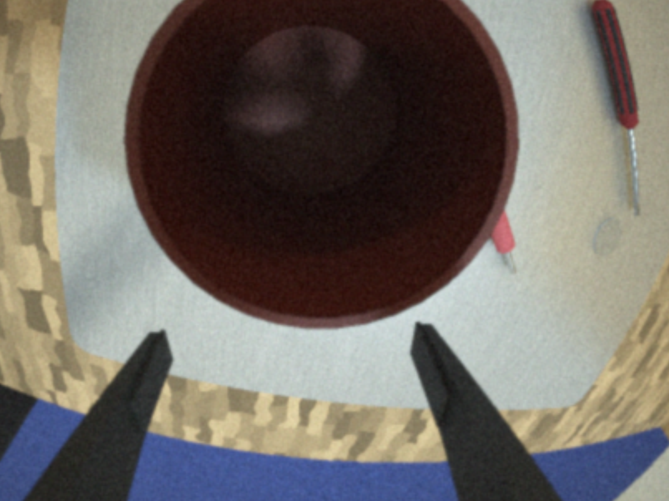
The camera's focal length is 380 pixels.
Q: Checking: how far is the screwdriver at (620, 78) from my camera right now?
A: 5.6 inches
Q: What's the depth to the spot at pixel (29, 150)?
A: 5.5 inches
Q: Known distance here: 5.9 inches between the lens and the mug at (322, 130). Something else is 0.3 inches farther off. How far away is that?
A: 6.2 inches
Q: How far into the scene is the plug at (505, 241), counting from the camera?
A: 6.8 inches
